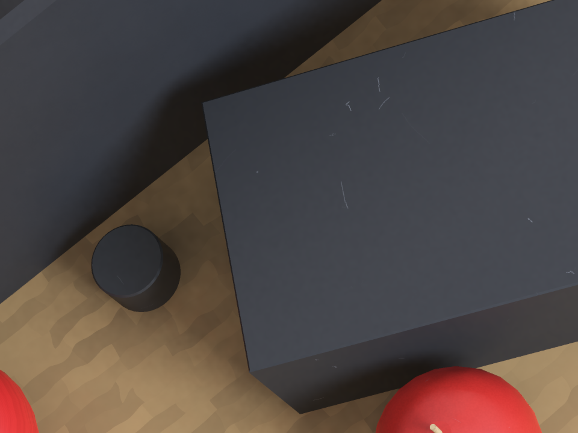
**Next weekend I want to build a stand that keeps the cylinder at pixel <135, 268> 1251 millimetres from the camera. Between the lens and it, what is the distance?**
~1129 millimetres.

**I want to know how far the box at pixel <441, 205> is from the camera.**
~1044 millimetres.

